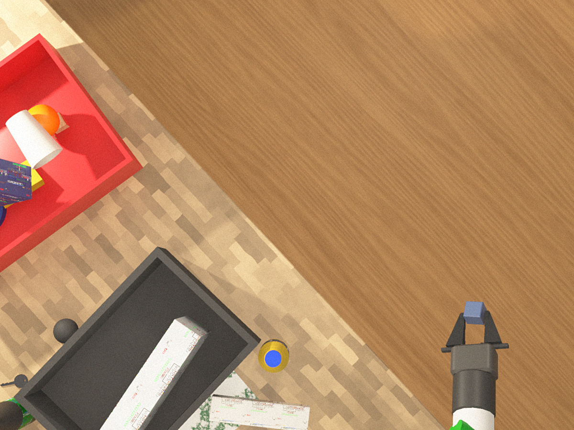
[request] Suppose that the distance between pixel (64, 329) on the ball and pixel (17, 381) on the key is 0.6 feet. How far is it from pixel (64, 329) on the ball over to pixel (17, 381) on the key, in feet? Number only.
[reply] 0.6
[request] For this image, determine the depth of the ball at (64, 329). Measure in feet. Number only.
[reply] 7.1
